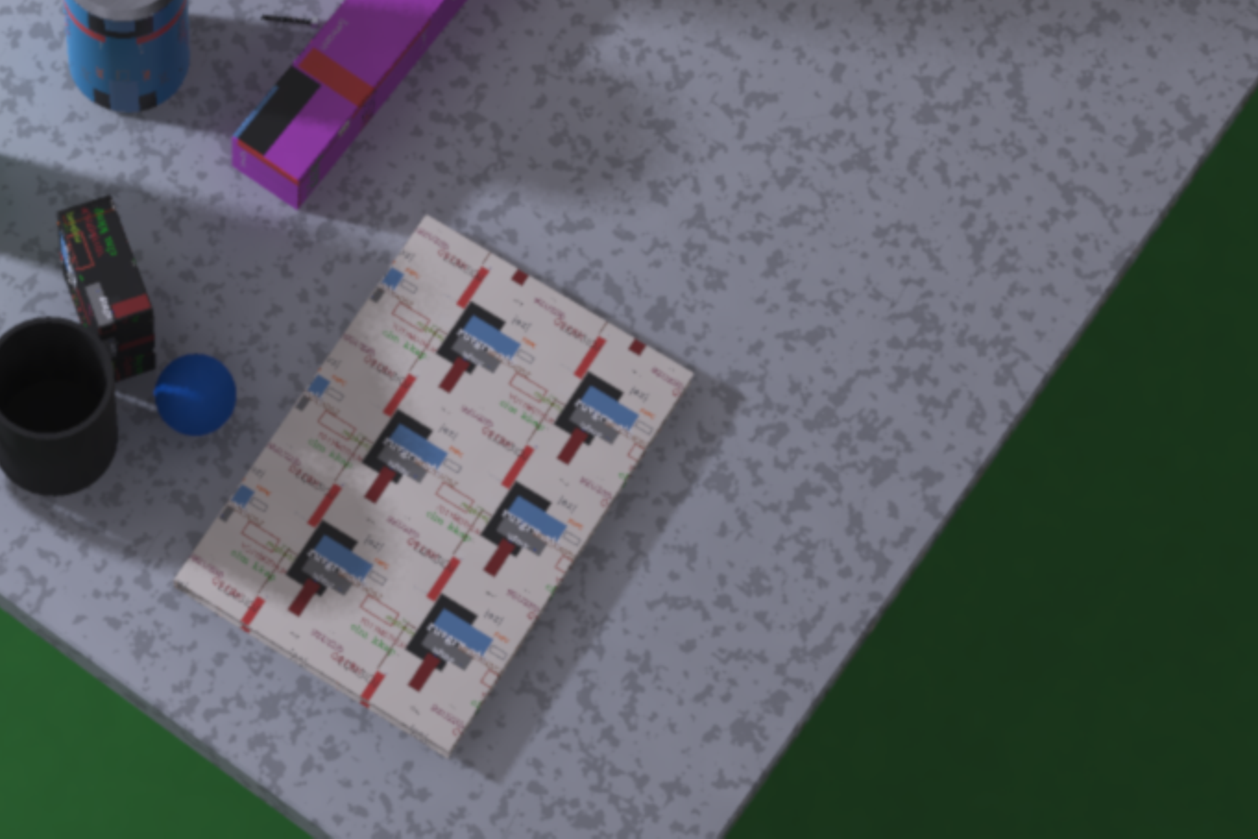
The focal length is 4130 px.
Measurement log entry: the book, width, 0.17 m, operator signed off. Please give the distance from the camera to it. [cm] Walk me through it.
Physical size = 17.0 cm (from the question)
Edges: (302, 395), (570, 568)
Size in the image = sqrt((570 - 302)^2 + (568 - 395)^2) = 319 px
Distance = focal length * physical size / size in the image = 4130 * 17.0 / 319 = 220.1 cm
